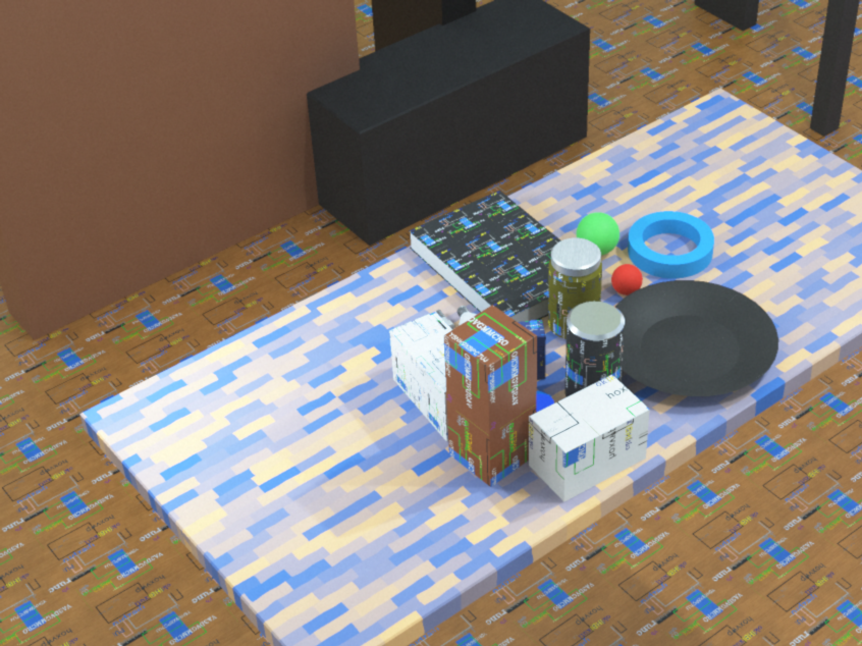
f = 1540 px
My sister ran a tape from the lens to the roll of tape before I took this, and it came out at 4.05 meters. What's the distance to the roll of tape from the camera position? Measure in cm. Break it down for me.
Depth ≈ 405.0 cm (from the question)
Answer: 405.0 cm
